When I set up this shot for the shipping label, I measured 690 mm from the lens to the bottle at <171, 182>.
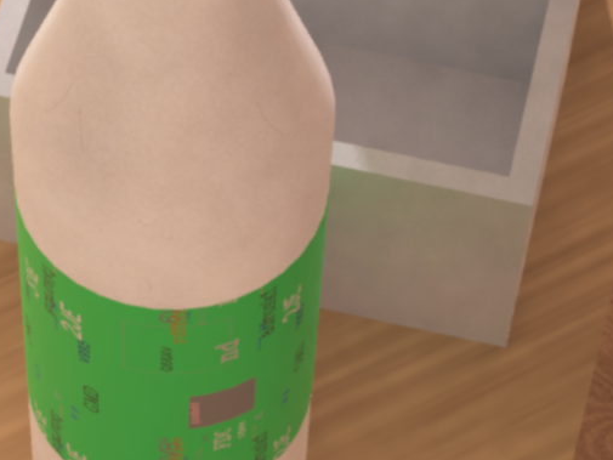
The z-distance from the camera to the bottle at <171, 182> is 690 mm.
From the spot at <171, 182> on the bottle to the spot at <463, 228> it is 176 mm.
